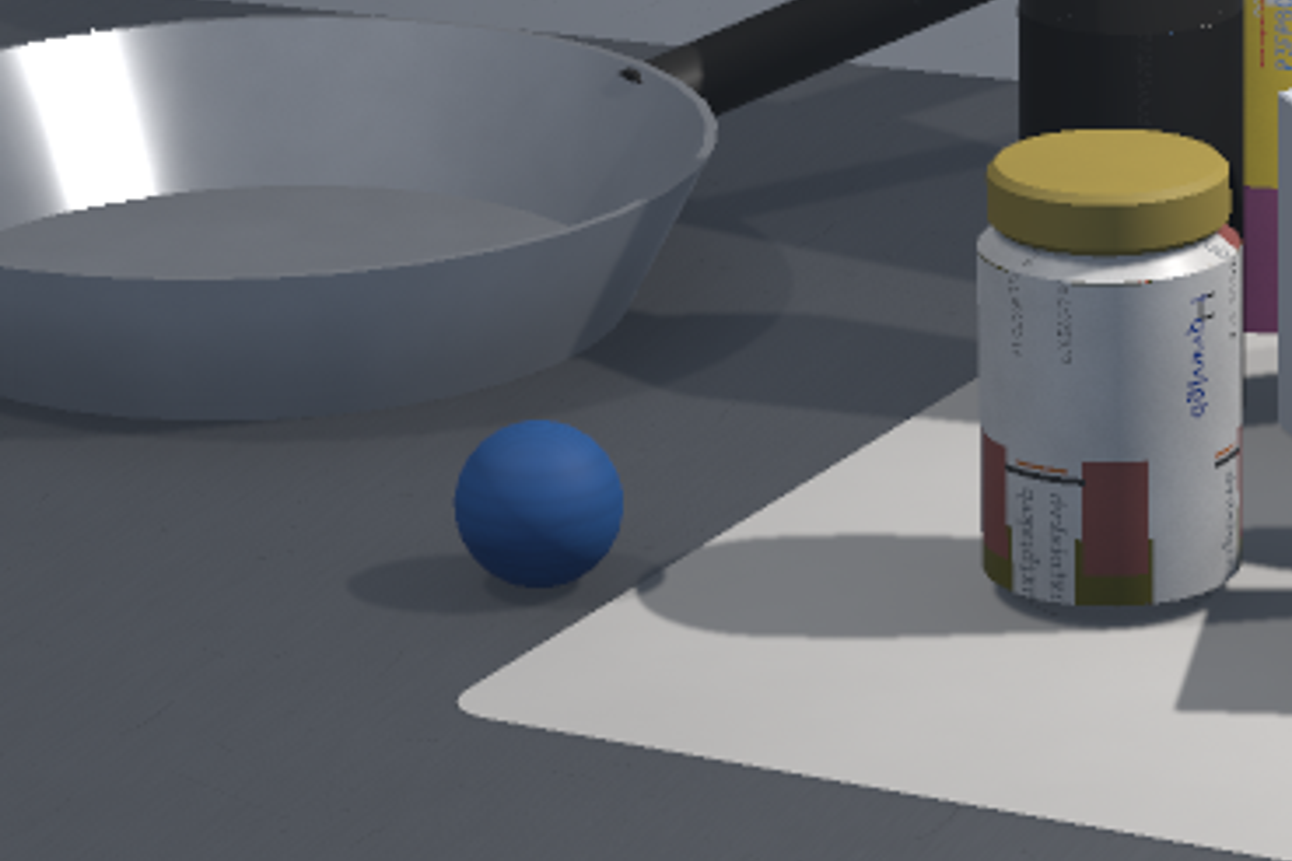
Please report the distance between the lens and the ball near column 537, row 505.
The depth is 1.8 meters.
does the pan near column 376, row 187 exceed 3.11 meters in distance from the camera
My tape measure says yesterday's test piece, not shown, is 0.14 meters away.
no
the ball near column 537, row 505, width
It measures about 0.04 meters.
